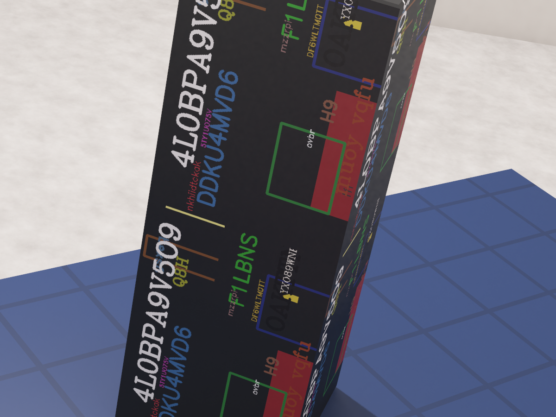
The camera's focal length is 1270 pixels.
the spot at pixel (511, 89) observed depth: 3.009 m
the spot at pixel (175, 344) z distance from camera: 0.45 m
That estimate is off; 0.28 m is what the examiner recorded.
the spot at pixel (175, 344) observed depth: 0.28 m
